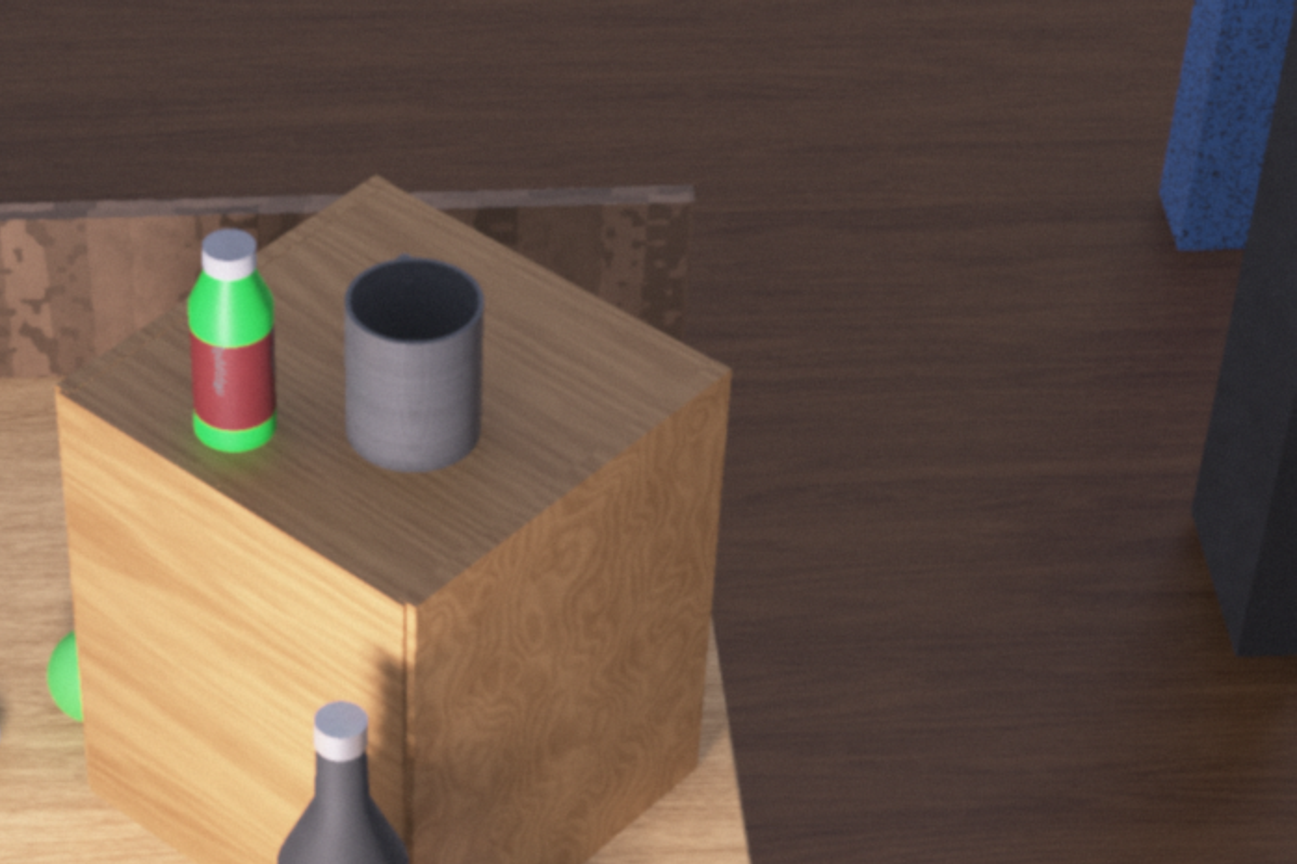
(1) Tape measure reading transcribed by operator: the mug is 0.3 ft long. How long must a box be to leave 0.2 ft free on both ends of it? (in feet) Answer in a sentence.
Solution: That comes to 0.7 ft.
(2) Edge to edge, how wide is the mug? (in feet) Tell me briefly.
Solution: 0.2 ft
